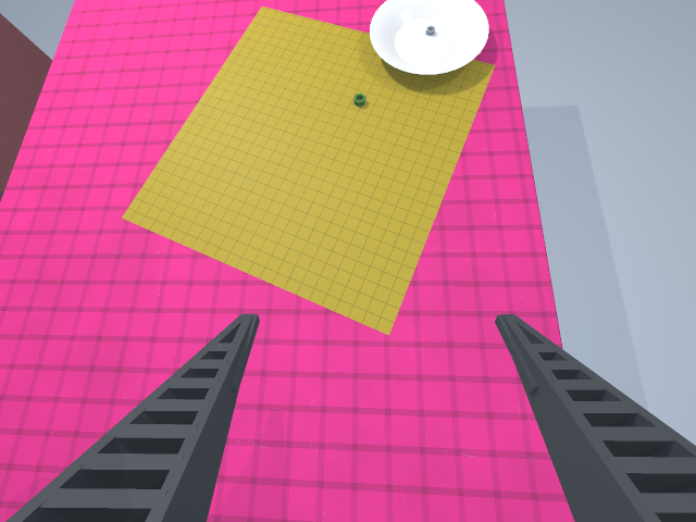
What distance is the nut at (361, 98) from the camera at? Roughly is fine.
approximately 36 centimetres
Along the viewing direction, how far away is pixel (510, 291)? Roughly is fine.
approximately 29 centimetres
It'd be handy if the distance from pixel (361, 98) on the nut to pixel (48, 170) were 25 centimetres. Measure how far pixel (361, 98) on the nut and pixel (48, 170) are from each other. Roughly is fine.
approximately 39 centimetres
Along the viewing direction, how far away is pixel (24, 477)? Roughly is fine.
approximately 28 centimetres
